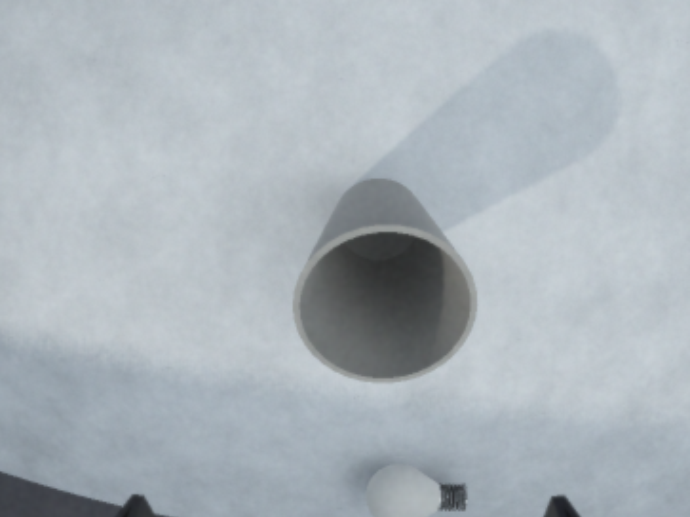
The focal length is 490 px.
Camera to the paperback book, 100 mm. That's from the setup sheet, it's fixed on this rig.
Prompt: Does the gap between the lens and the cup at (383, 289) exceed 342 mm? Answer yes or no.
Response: No

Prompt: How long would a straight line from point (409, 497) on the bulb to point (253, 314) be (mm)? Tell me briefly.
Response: Roughly 191 mm.

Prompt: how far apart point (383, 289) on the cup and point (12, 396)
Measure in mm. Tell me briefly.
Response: About 382 mm, straight-line.

